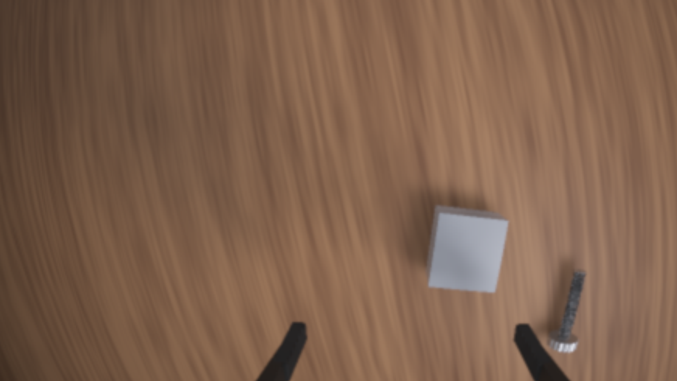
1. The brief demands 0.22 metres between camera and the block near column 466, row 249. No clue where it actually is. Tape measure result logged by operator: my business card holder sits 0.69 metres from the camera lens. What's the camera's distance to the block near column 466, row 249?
Around 0.178 metres.
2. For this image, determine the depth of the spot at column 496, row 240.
Around 0.175 metres.
